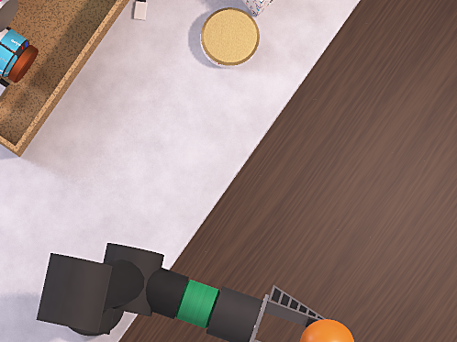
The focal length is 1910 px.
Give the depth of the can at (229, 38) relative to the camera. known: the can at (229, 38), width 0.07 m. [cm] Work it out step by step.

Real span = 7.0 cm (given)
Edges: (200, 37), (259, 37)
Span in the image = 259 - 200 = 59 px
Depth = focal length * real span / span in the image = 1910 * 7.0 / 59 = 226.6 cm
